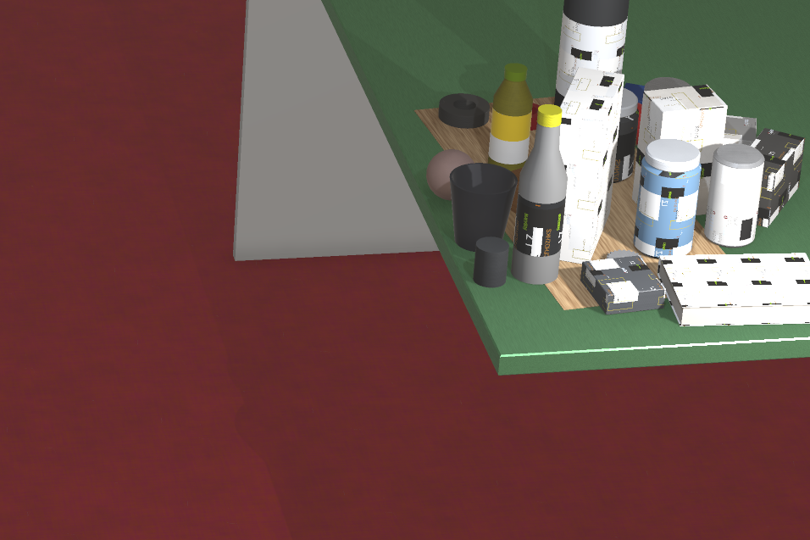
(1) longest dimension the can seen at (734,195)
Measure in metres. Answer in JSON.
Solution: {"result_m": 0.13}
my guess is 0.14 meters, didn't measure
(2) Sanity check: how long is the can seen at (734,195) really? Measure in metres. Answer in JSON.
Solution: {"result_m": 0.13}
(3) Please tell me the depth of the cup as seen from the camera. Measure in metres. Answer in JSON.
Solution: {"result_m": 4.63}
